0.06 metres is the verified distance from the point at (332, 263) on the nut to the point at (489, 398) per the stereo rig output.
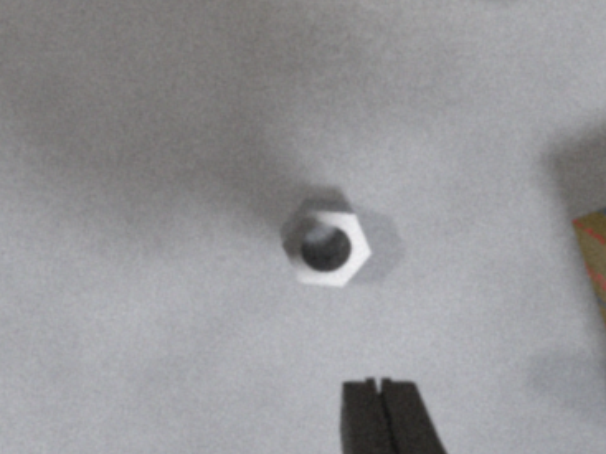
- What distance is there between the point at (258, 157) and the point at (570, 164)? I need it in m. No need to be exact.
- approximately 0.07 metres
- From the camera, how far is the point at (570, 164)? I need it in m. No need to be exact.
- approximately 0.14 metres
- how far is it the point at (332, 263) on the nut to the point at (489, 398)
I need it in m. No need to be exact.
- 0.06 metres
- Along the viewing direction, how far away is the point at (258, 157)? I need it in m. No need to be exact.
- approximately 0.14 metres
